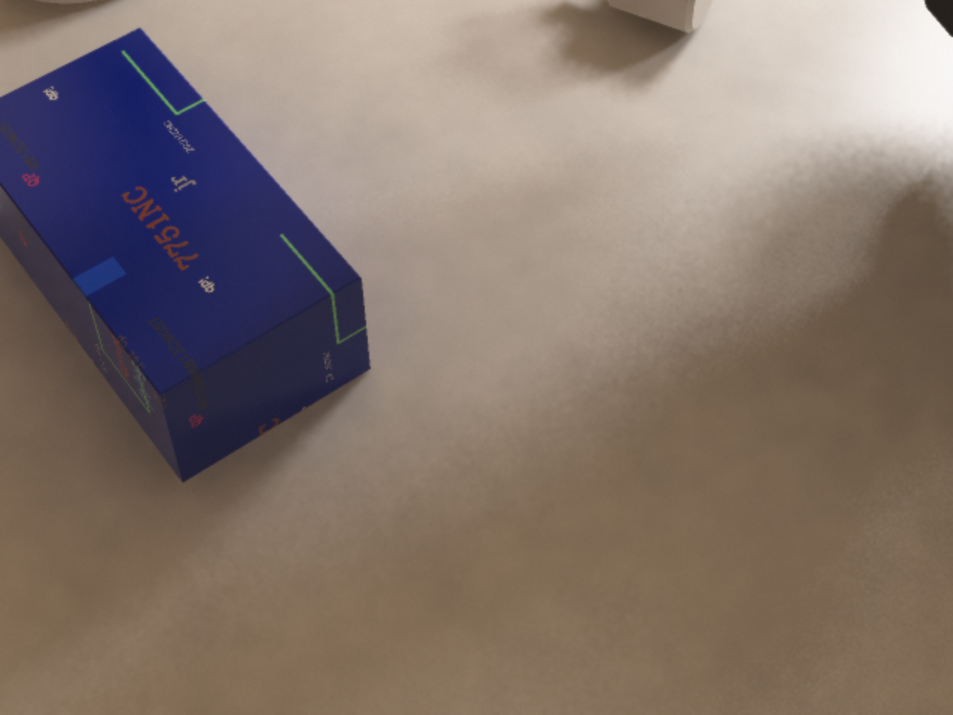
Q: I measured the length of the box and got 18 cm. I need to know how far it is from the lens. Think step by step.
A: Physical size ≈ 18.0 cm (given)
Opposite edges: (45, 75), (296, 413)
Apparent size = √((296 - 45)² + (413 - 75)²) = 421 px
Focal length ≈ 1840 px
Distance from the camera = focal length · physical size / apparent size = 1840 · 18.0 / 421 = 78.7 cm
